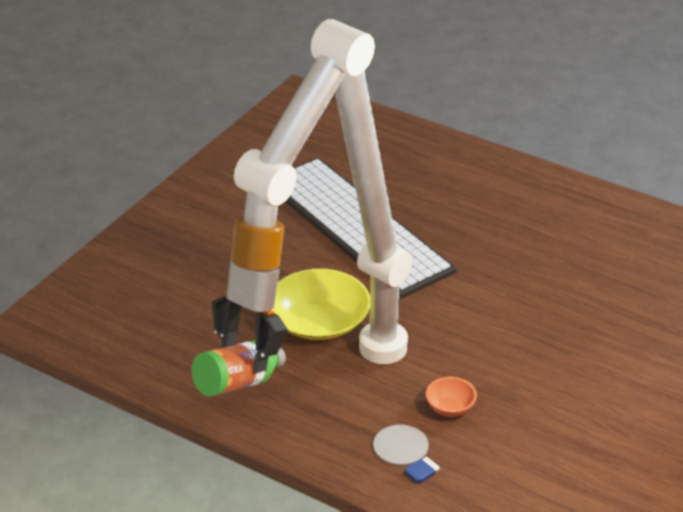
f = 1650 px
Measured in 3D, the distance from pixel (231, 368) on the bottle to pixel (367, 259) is 0.37 m.
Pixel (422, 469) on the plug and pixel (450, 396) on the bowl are 0.18 m apart.
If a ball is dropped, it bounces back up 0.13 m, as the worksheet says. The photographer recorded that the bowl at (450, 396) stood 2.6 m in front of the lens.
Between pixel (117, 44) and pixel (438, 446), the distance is 2.66 m.
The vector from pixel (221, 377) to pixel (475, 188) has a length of 0.9 m.
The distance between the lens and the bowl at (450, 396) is 2.6 m.
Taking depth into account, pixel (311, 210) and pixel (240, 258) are 0.68 m apart.
